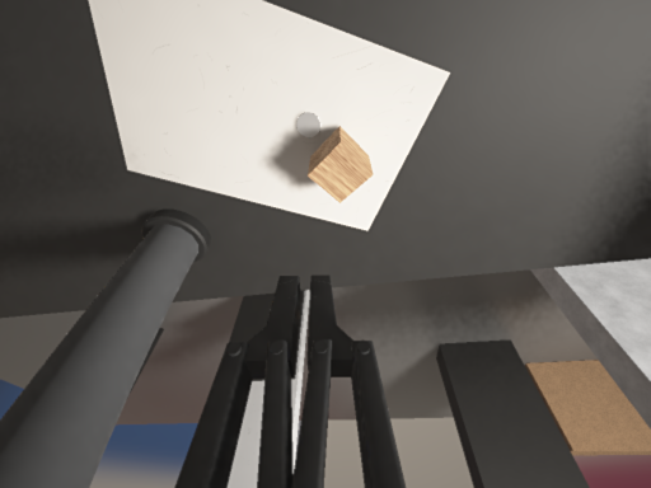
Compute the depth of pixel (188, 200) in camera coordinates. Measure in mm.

352

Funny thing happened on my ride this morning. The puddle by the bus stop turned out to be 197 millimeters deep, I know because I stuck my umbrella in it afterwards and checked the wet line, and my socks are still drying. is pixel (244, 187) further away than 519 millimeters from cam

No.

